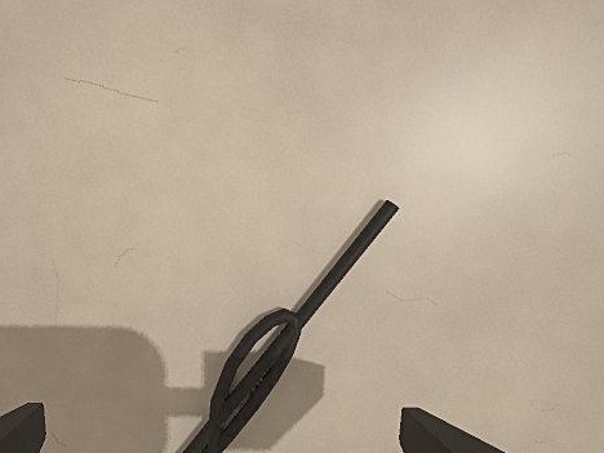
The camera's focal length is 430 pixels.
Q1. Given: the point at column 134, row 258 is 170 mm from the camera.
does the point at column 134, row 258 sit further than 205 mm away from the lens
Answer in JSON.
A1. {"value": false}

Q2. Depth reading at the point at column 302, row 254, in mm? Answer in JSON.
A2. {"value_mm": 183}

